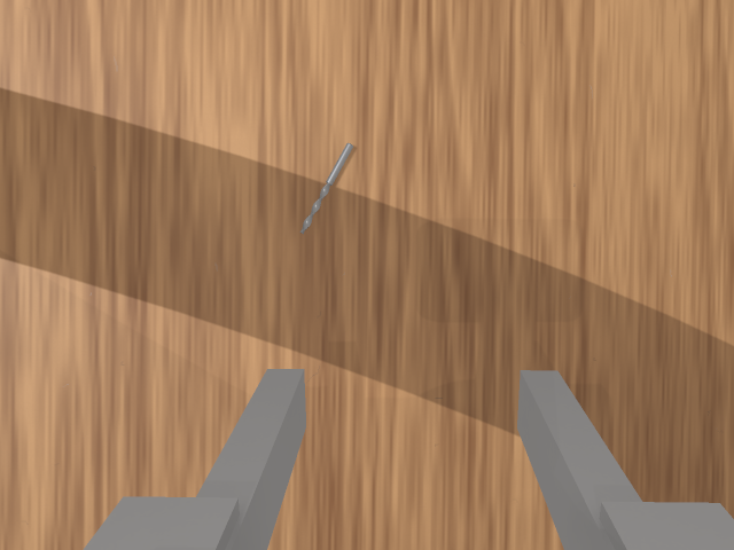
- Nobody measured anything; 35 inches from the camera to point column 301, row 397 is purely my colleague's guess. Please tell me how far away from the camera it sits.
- Its depth is about 6 inches.
